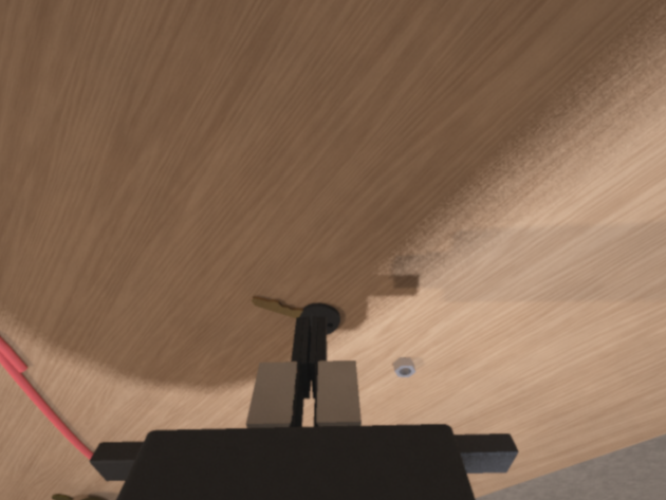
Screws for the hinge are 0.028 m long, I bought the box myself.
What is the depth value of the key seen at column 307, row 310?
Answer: ~0.187 m
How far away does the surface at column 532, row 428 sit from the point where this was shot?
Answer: ~0.267 m
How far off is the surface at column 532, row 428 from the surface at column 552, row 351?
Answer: ~0.104 m
